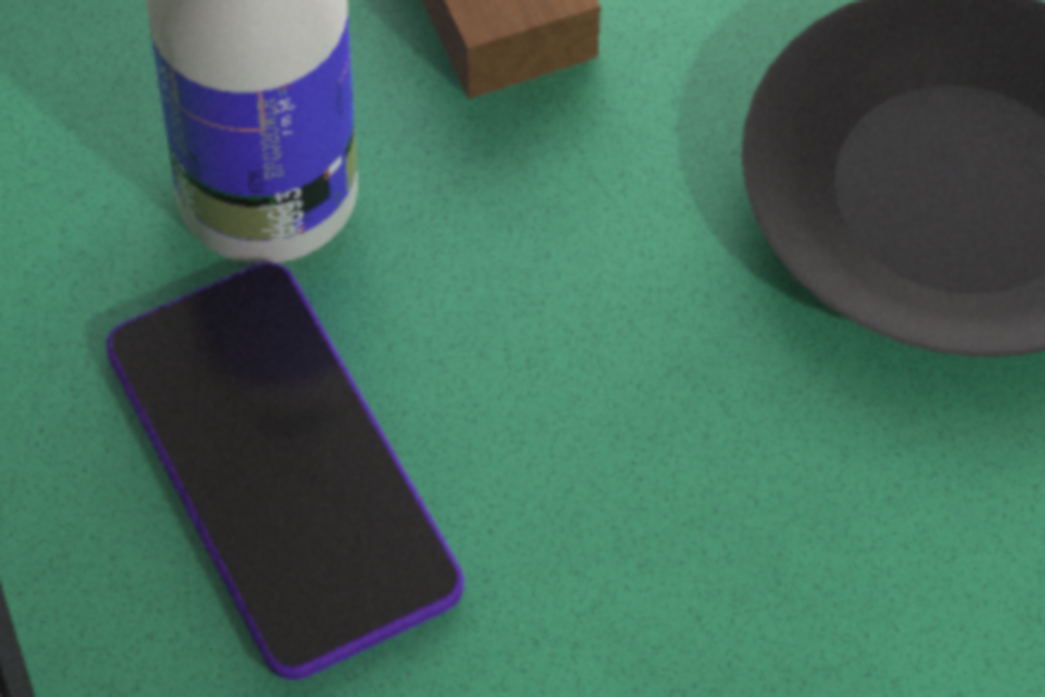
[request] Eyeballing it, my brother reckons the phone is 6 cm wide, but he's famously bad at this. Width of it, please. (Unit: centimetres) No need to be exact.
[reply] 7 cm
